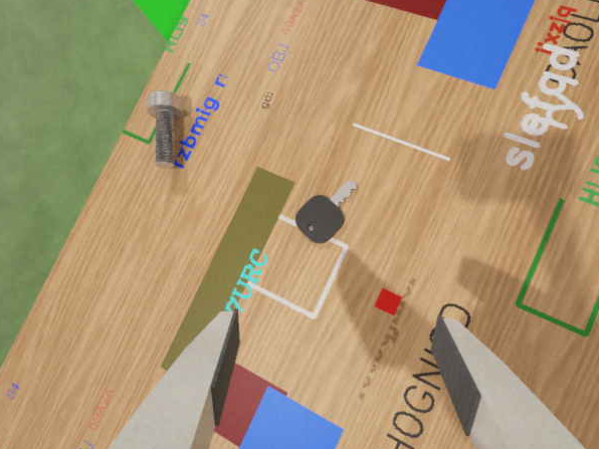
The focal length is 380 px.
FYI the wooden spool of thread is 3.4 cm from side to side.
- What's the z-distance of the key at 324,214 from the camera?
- Estimated at 23.1 cm.
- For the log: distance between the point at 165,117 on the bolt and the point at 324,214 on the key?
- It's about 12.4 cm.
